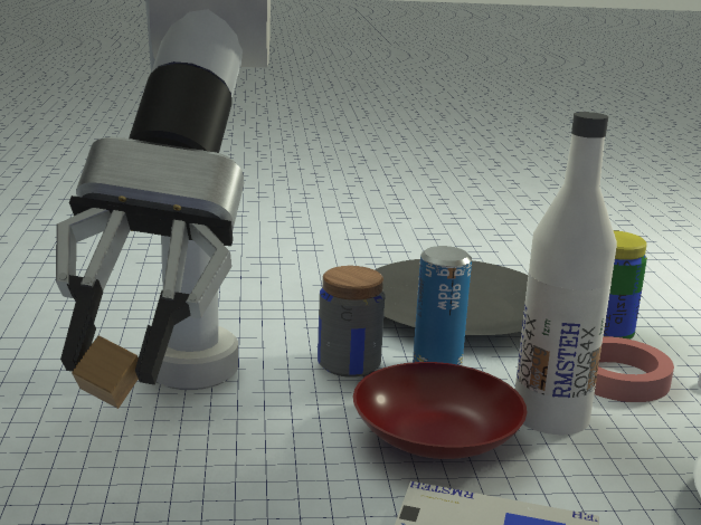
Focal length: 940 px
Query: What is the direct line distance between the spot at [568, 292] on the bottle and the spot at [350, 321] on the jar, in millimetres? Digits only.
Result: 230
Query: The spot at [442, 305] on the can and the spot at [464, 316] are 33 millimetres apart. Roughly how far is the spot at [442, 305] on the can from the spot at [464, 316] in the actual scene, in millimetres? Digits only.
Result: 33
